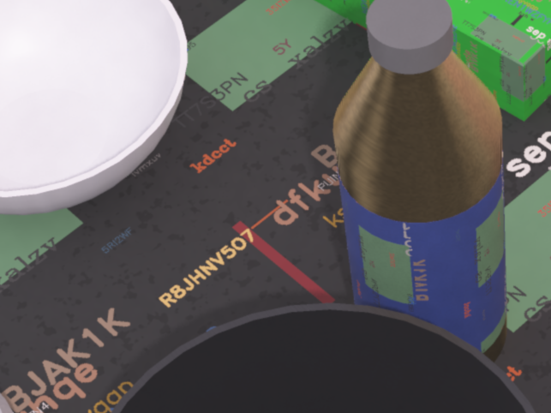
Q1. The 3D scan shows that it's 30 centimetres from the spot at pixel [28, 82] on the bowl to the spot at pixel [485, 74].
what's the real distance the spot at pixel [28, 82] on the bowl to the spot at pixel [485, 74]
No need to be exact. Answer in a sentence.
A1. I get 30 centimetres.

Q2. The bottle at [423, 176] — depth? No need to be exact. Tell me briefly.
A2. 100 centimetres.

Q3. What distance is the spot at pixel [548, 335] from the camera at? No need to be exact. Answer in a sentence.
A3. The camera is 116 centimetres from the spot at pixel [548, 335].

